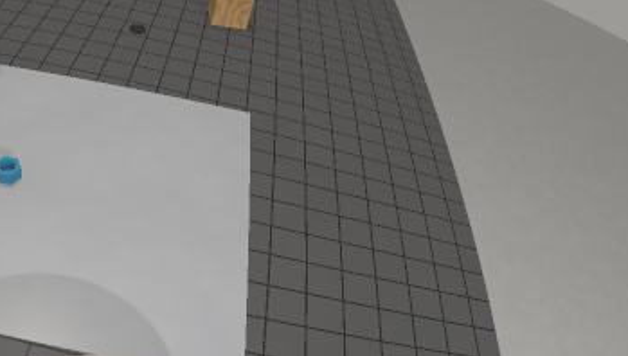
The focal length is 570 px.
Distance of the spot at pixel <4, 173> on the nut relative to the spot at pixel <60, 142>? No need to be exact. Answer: 0.06 m
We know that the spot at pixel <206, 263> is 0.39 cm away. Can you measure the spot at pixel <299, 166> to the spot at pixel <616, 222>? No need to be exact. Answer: 2.52 m
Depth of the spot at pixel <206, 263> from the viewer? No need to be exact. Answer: Roughly 0.39 m. The 0.39 cm figure must have the wrong number or unit.
